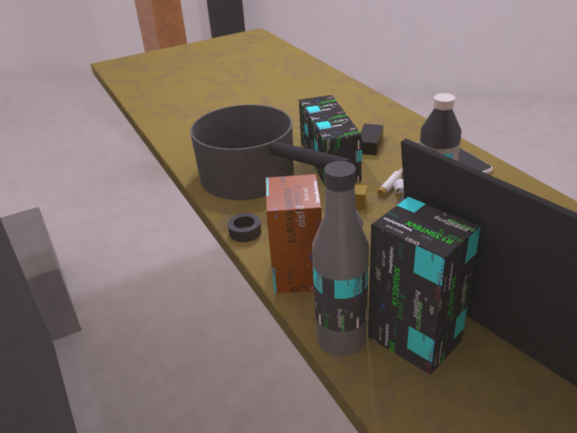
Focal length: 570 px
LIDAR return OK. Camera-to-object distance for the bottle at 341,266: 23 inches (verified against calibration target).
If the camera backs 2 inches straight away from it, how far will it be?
25 inches

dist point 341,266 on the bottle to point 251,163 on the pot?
roughly 14.5 inches

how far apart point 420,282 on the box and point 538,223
roughly 4.9 inches

